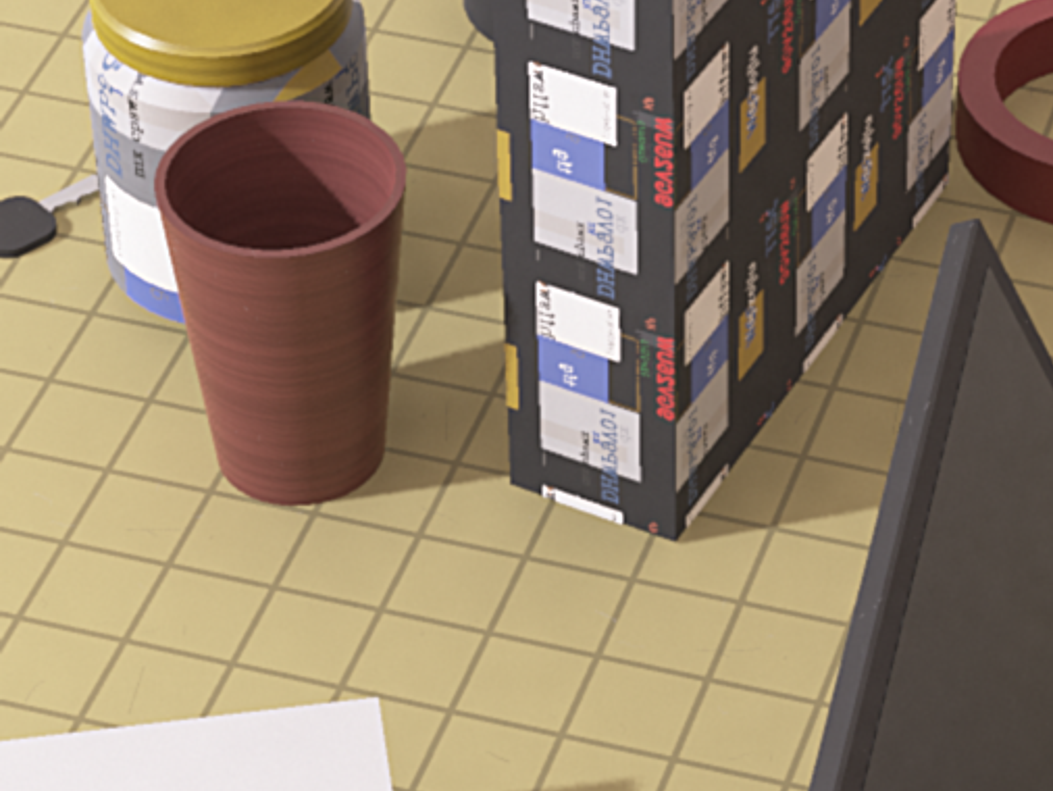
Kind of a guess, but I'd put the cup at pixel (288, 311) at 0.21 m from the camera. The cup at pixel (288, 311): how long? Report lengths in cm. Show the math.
Distance from the camera: about 131.8 cm
Edge pixels: (279, 103), (279, 504)
Apparent span = 504 - 103 = 401 px
Focal length: about 4510 px
True span = distance from the camera * apparent span / focal length = 131.8 * 401 / 4510 = 11.7 cm
